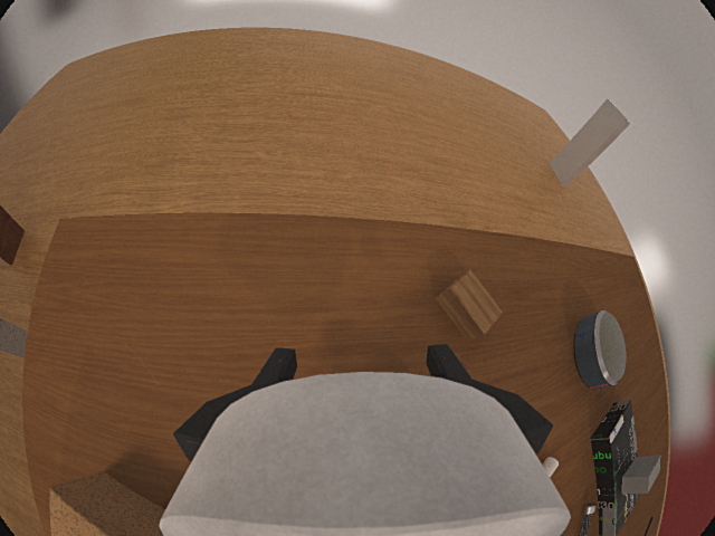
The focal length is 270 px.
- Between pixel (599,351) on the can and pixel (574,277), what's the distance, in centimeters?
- I get 11.4 centimeters.
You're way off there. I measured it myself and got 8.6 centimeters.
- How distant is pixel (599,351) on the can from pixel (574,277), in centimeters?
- 8.6 centimeters
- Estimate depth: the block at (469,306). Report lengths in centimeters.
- It's 13.2 centimeters away.
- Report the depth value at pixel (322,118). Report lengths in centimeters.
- It's 129.1 centimeters away.
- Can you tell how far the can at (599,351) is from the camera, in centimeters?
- It's 13.5 centimeters away.
